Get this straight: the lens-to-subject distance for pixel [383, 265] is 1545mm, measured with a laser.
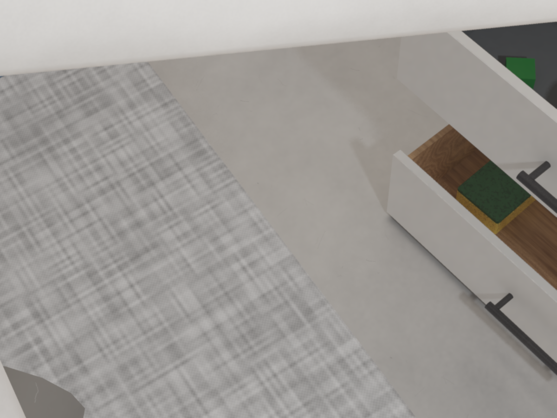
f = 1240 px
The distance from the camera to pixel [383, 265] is 1545mm.
